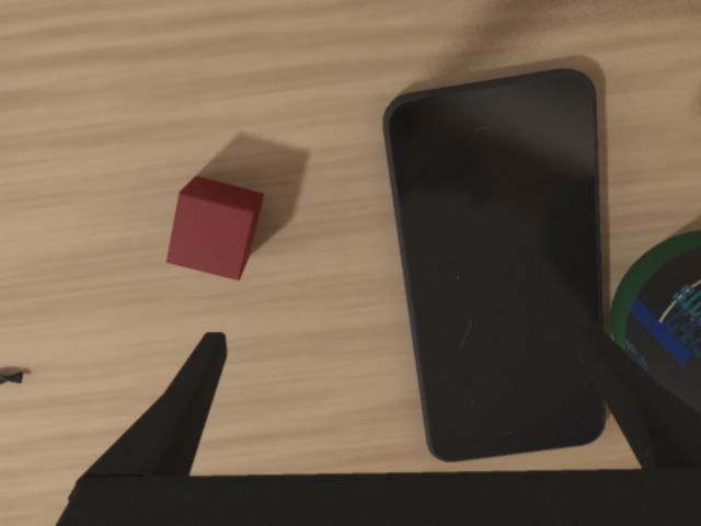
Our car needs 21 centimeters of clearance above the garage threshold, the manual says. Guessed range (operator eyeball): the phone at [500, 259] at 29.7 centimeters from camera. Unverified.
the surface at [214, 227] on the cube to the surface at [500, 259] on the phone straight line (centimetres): 10.3
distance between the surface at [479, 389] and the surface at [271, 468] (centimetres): 9.6
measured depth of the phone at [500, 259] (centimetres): 24.4
